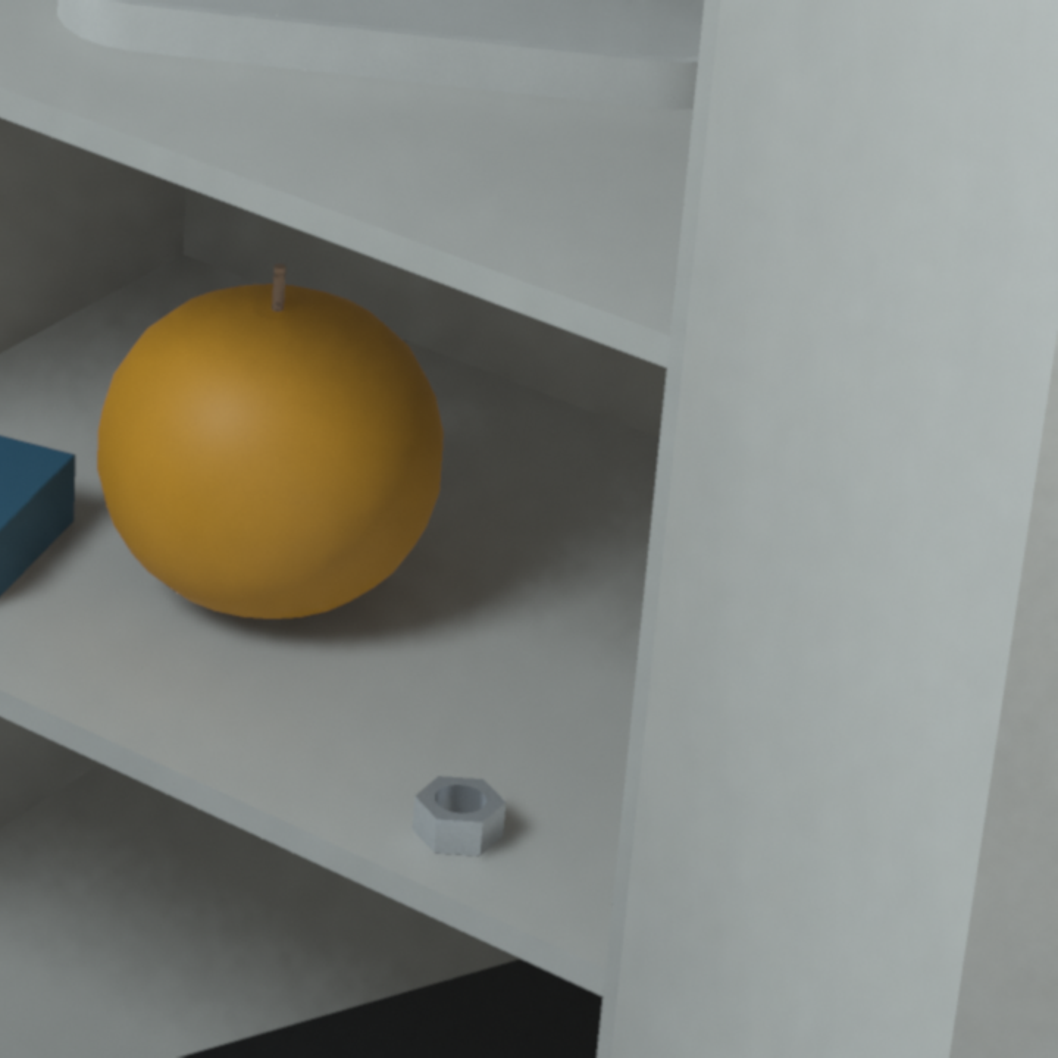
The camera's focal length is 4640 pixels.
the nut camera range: 93.6 cm
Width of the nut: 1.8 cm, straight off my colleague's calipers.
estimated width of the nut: 1.8 cm
